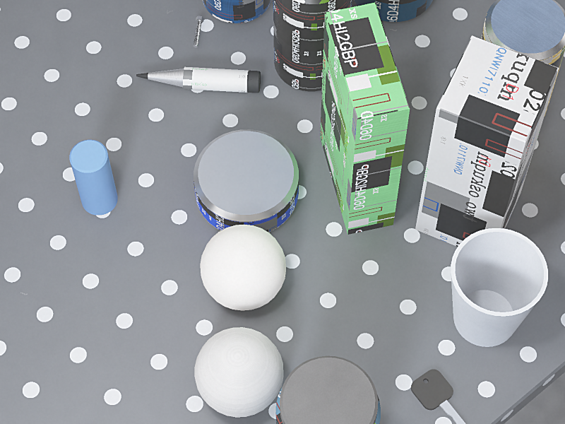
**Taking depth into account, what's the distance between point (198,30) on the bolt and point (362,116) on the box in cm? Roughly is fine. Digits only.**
29

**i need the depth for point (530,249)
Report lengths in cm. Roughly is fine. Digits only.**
105

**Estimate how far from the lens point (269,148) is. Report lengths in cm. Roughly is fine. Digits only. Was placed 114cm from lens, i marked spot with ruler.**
114

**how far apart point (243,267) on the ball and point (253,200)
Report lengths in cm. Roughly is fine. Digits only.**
8

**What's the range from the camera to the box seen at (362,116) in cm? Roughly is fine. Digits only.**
98

